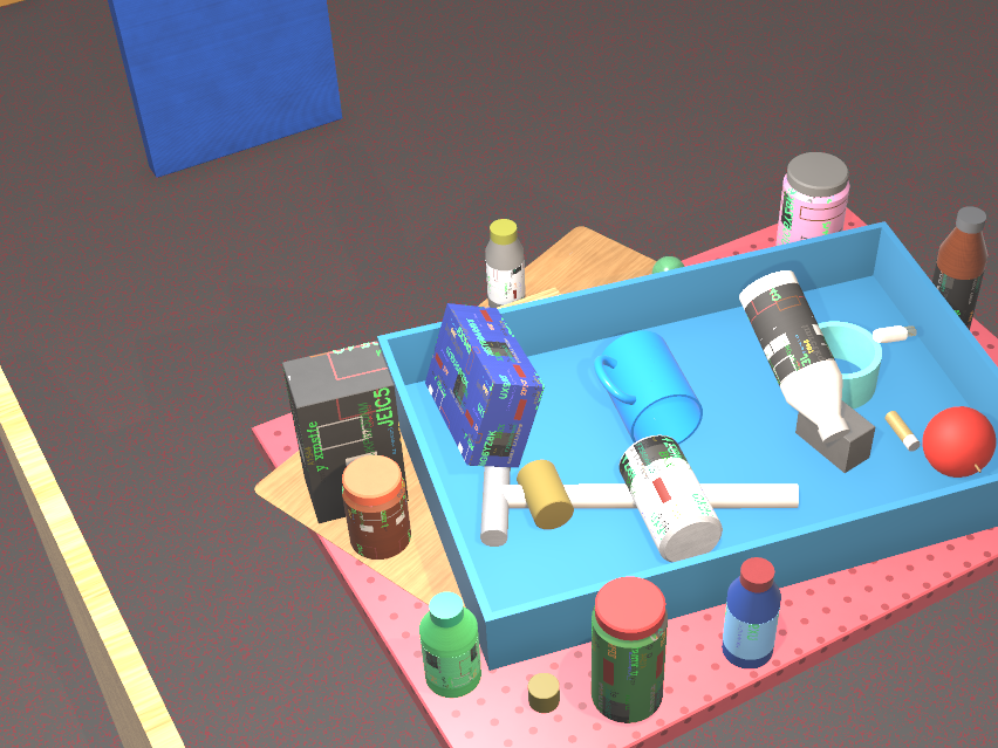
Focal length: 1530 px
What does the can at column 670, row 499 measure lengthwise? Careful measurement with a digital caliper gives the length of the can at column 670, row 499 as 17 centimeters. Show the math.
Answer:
Real span = 17.0 cm (given)
Answer: 17.0 cm
